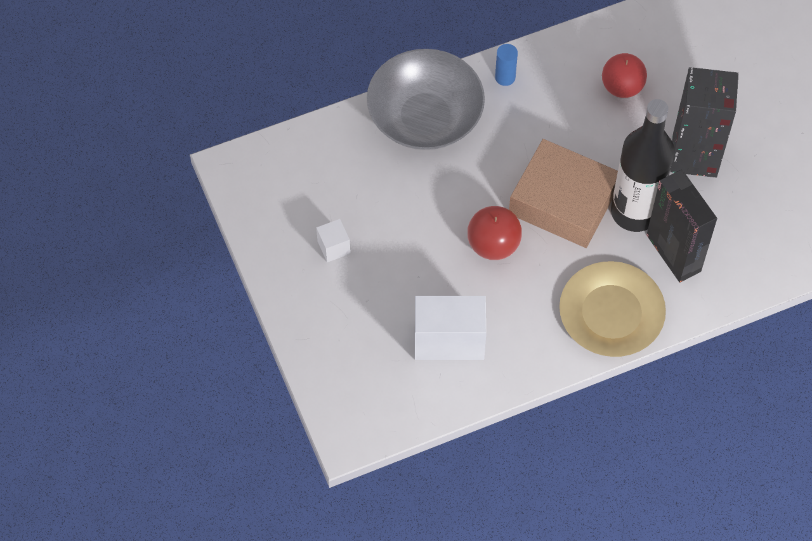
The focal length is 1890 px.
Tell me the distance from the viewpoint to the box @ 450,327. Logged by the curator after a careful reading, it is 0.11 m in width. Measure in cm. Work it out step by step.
Real size = 11.0 cm (given)
Edge pixels: (415, 327), (486, 327)
Size in the image = 486 - 415 = 71 px
Depth = focal length * real size / size in the image = 1890 * 11.0 / 71 = 292.8 cm
